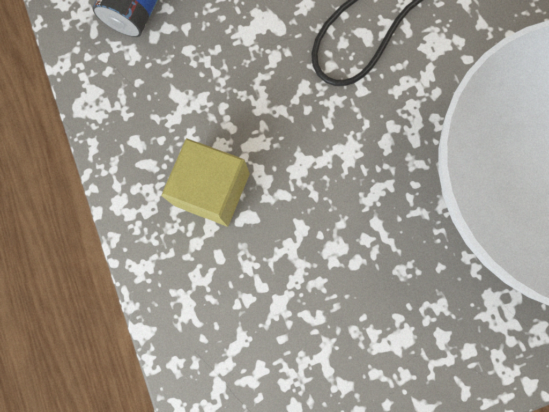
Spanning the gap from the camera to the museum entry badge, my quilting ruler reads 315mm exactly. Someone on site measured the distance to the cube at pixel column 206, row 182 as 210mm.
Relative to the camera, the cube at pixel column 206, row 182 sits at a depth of 210mm.
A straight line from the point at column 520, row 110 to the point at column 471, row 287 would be 81mm long.
